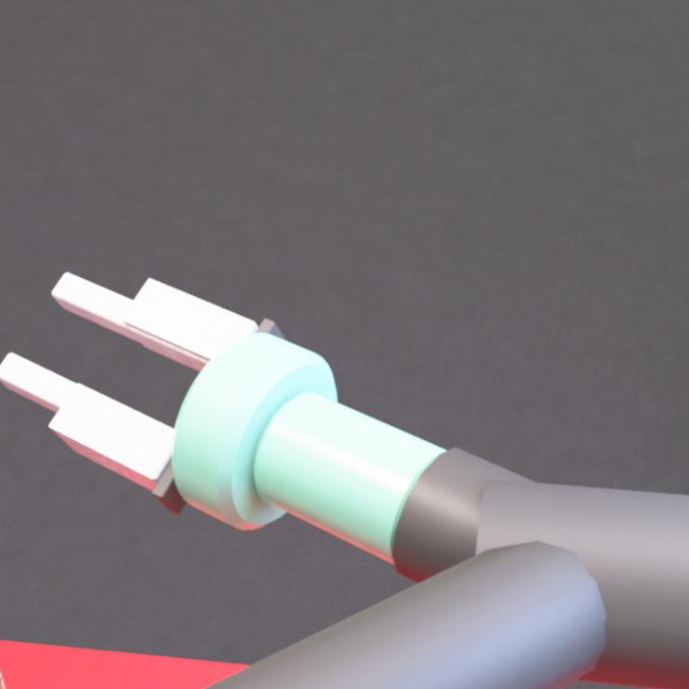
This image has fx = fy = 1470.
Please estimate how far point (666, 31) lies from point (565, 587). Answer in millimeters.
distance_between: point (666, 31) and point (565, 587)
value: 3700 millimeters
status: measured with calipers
3700 millimeters
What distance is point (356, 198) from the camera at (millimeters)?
3491 millimeters
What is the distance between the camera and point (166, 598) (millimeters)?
2498 millimeters
